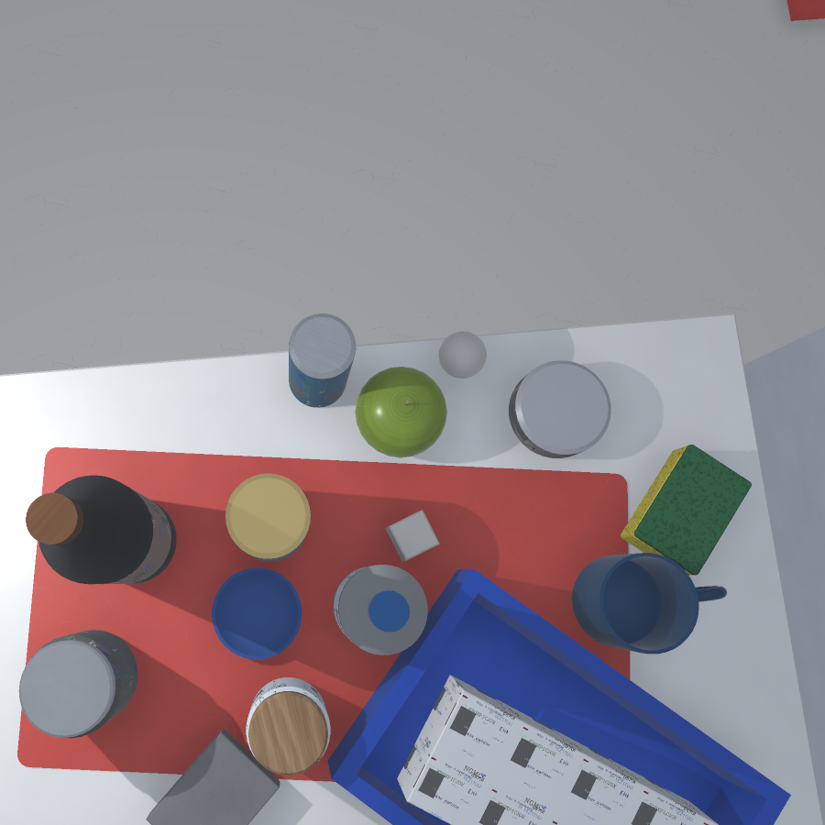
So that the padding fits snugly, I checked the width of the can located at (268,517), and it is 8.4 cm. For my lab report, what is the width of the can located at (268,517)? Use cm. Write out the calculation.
True size ≈ 8.4 cm (as stated)
So the width is 8.4 cm.
